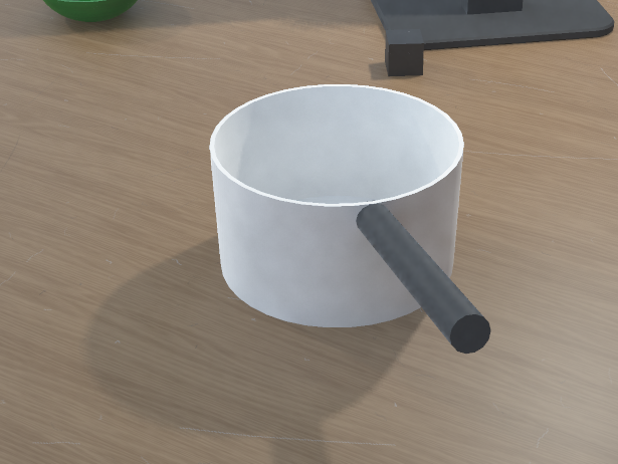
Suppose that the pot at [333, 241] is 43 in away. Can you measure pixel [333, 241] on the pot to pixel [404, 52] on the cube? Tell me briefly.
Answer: It comes to 20.9 in.
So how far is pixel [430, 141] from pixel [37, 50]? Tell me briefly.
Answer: 25.5 in
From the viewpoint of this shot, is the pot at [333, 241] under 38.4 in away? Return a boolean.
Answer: False
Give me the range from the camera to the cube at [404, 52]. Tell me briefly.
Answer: The depth is 61.5 in.
